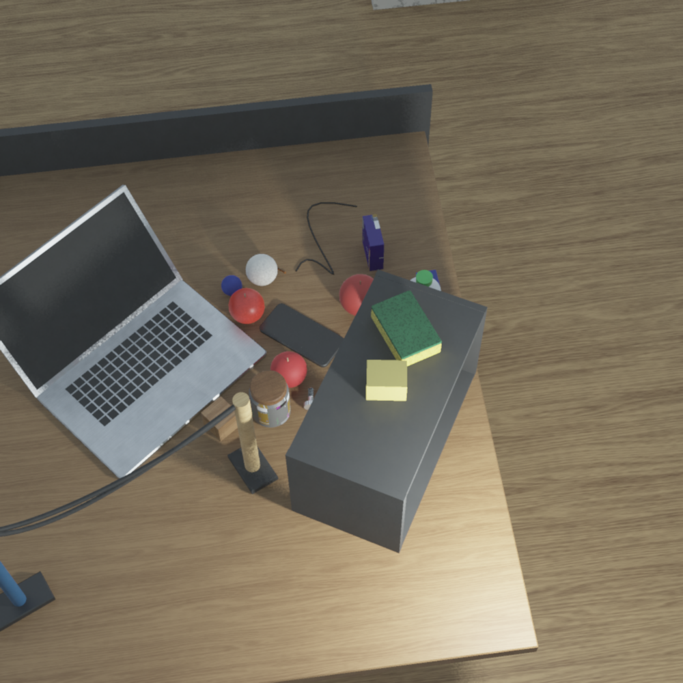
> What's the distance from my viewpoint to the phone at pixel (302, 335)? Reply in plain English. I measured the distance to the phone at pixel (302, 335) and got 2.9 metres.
2.9 metres, going by the figure you gave.
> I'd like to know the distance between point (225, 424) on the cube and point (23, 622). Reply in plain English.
It comes to 0.62 metres.
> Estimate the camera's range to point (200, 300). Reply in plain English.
The depth is 2.95 metres.
